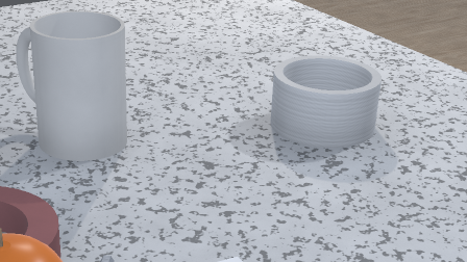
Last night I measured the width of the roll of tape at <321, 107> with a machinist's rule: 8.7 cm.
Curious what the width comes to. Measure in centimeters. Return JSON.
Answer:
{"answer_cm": 8.7}
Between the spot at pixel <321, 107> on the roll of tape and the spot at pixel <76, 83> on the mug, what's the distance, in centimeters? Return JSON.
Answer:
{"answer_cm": 19.8}
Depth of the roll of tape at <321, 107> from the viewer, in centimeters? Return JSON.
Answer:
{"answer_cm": 69.6}
